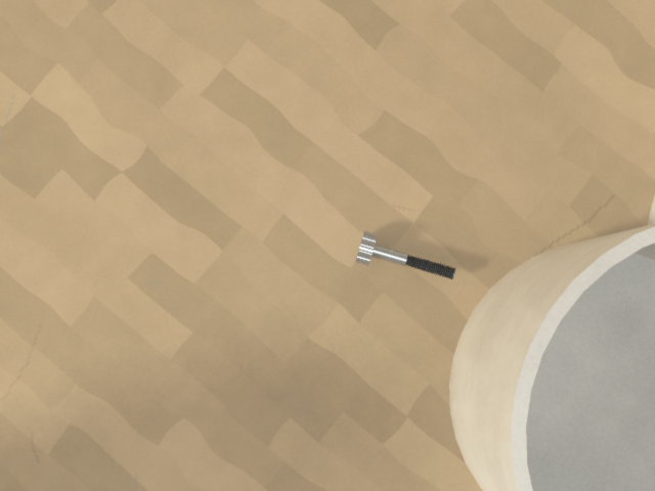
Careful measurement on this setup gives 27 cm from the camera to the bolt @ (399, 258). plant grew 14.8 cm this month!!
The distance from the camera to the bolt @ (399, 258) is 27 cm.
